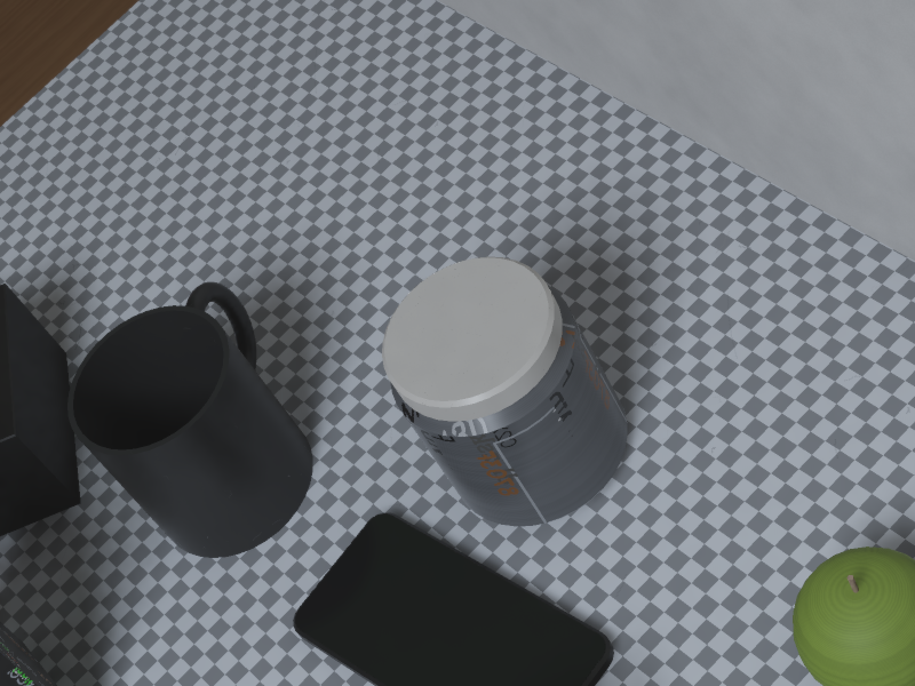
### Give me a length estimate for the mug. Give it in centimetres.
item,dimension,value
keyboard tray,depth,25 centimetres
13 centimetres

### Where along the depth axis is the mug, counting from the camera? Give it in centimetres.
99 centimetres

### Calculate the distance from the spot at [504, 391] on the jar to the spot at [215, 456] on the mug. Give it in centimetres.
16 centimetres

